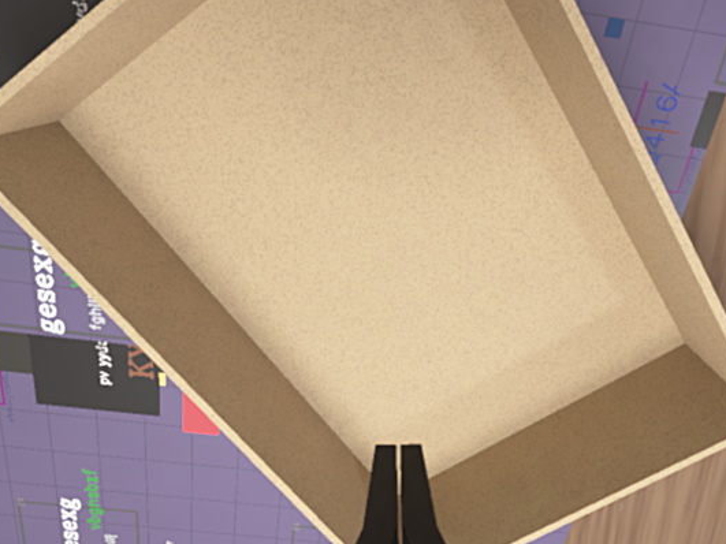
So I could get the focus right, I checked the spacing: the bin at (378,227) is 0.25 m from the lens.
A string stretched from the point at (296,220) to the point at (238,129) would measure 0.05 m.
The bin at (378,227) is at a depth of 0.25 m.
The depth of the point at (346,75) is 0.23 m.
